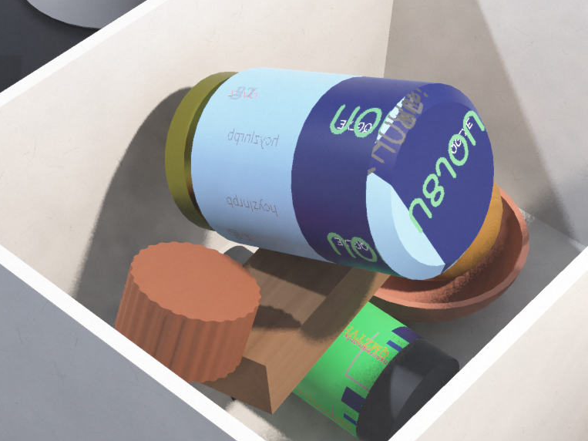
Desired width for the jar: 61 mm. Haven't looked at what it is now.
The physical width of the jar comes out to 68 mm.
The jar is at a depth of 538 mm.
